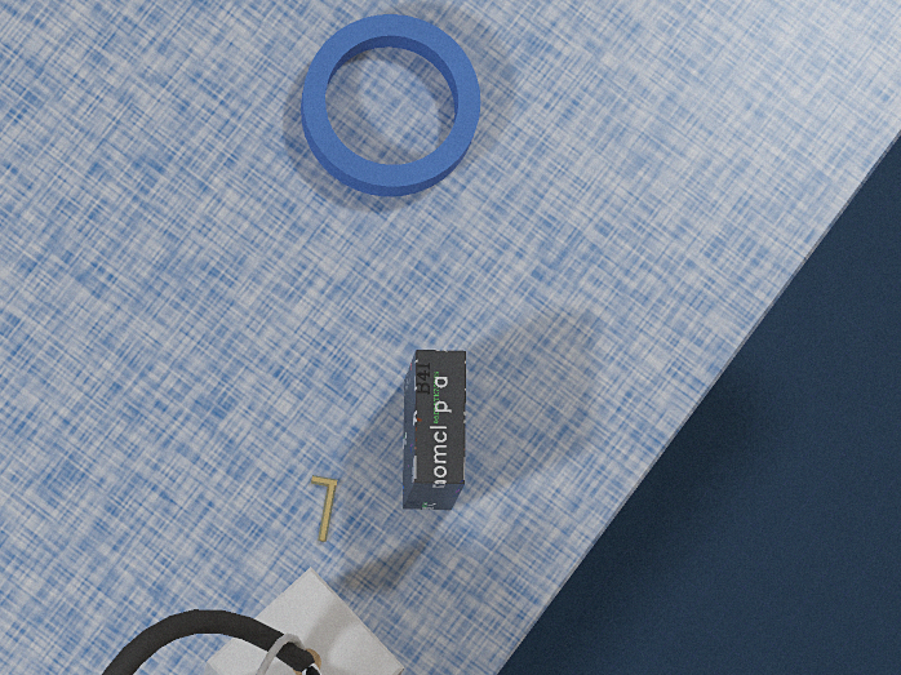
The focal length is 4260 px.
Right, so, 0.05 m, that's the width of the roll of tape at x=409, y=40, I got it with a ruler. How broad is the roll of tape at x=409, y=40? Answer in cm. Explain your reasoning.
Real size ≈ 5.0 cm (as stated)
So the width is 5.0 cm.
